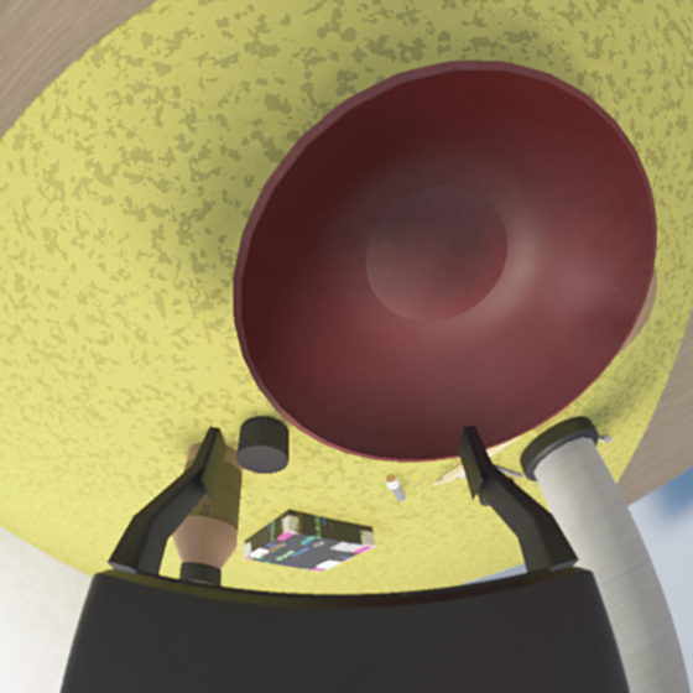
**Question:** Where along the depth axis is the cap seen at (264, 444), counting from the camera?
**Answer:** 224 mm.

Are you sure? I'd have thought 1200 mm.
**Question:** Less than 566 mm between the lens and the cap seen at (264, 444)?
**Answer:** Yes.

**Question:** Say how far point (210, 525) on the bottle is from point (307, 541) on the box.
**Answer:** 162 mm.

